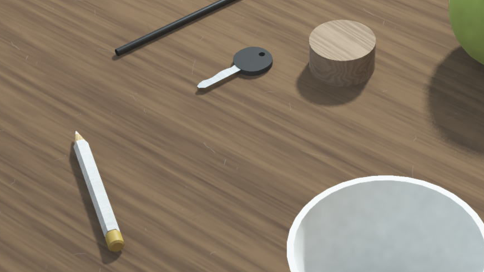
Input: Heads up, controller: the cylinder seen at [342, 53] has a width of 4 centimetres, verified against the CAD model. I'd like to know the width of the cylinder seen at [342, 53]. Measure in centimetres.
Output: 4 centimetres
